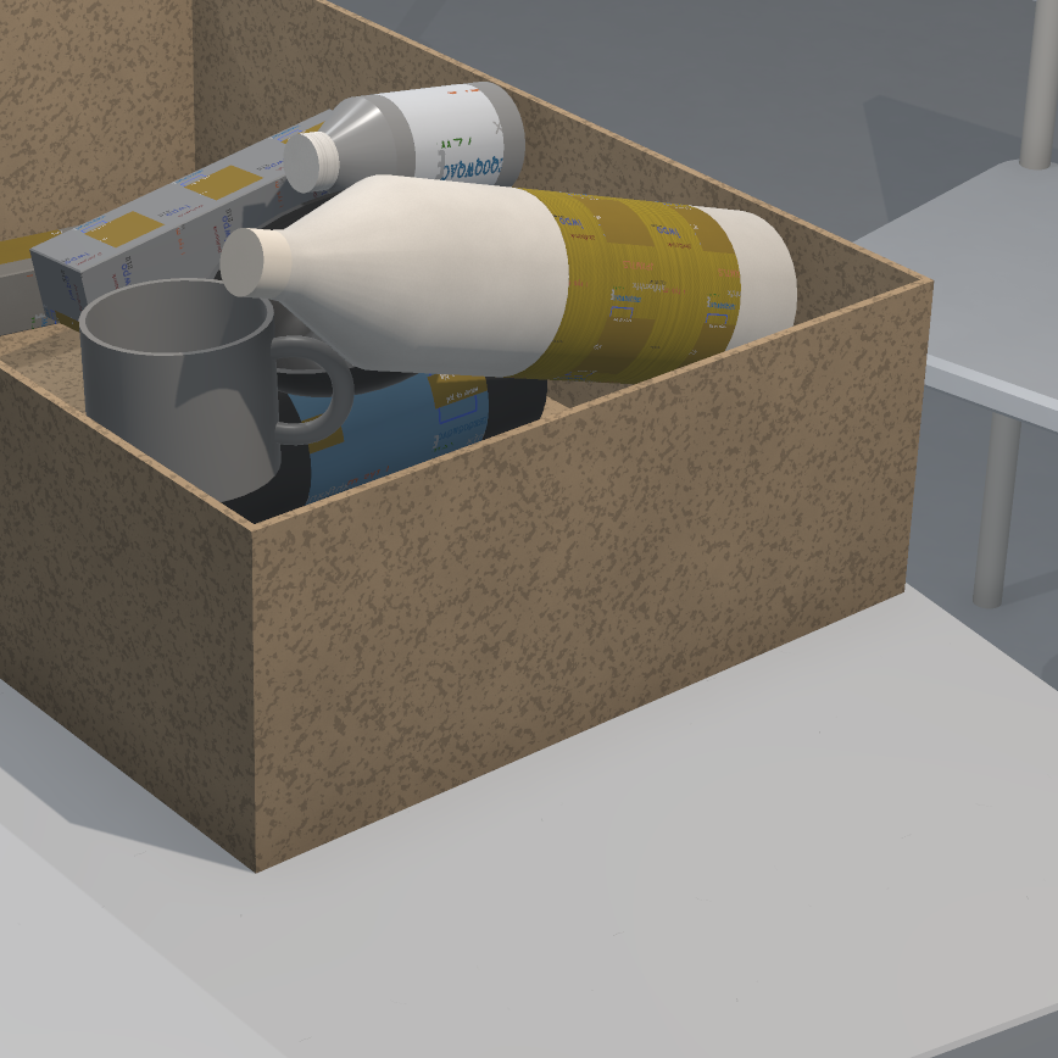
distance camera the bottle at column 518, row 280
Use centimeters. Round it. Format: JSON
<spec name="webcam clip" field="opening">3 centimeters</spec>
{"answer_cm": 155}

